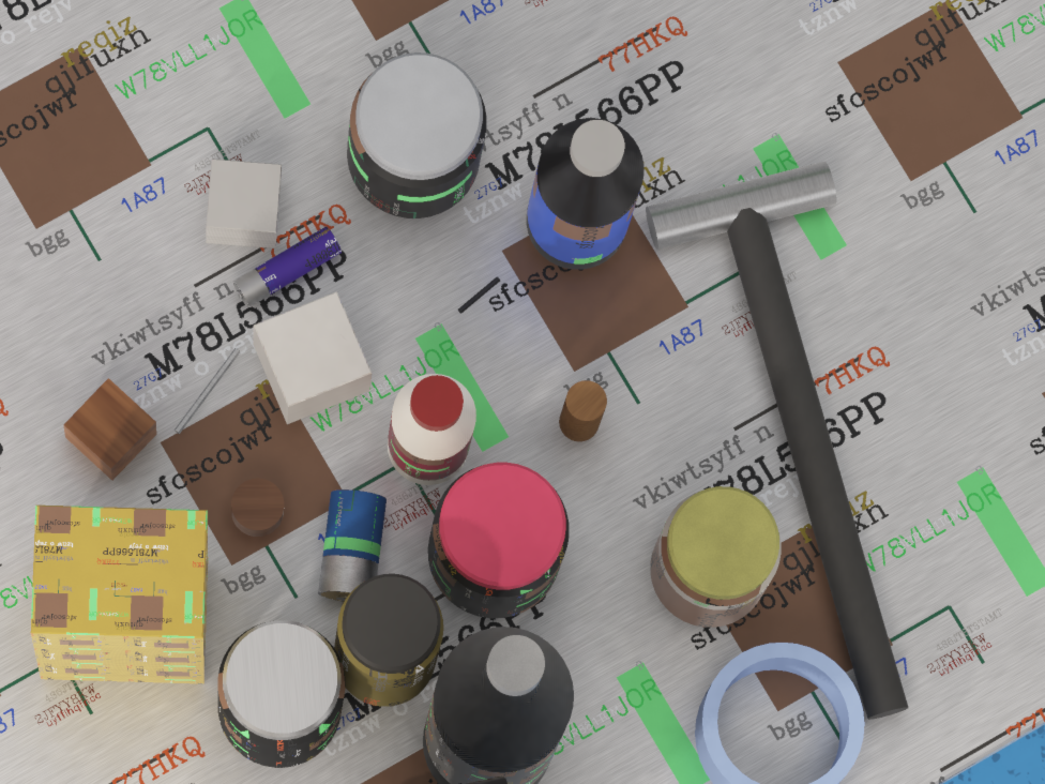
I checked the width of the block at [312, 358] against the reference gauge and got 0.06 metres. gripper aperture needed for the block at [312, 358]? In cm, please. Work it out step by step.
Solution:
Actual size: about 6.0 cm, as given
So the width is 6.0 cm.
